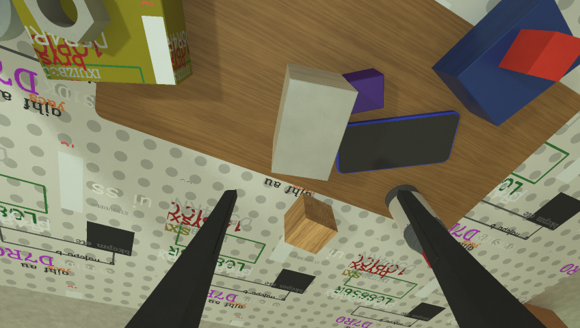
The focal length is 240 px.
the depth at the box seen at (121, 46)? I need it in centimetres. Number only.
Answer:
19.4
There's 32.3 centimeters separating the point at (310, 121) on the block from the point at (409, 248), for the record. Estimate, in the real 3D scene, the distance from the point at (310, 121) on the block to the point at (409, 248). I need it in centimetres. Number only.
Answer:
32.3
